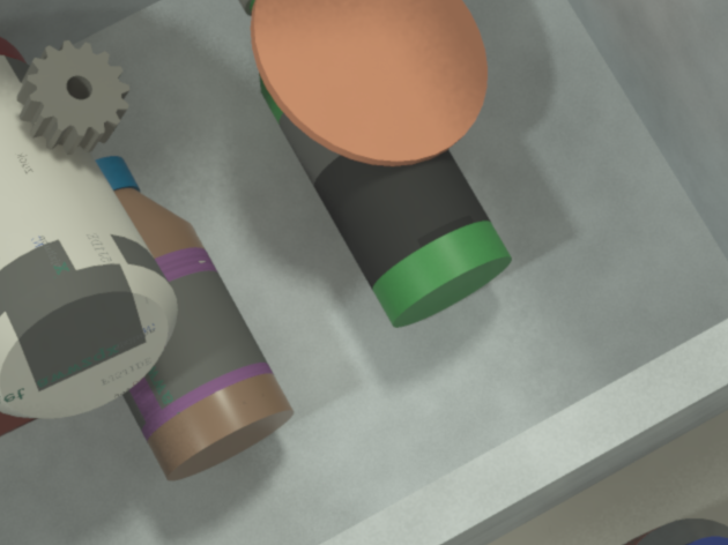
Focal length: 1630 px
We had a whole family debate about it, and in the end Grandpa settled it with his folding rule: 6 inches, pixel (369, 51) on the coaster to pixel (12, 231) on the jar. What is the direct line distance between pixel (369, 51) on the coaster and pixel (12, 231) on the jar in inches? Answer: 6 inches
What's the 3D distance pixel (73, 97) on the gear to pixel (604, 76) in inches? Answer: Around 8.4 inches
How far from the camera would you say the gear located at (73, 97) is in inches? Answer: Around 21 inches
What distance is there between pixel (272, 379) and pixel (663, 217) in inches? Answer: Around 6.5 inches
